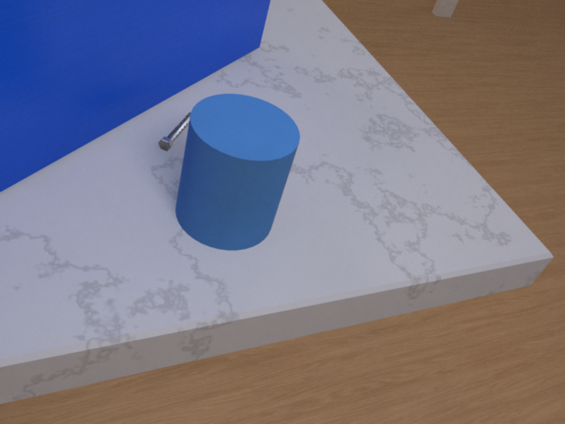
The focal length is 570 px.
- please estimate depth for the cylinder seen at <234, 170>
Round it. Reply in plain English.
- The depth is 9 in.
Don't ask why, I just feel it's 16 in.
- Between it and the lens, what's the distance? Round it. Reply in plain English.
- Roughly 9 in from the viewpoint.
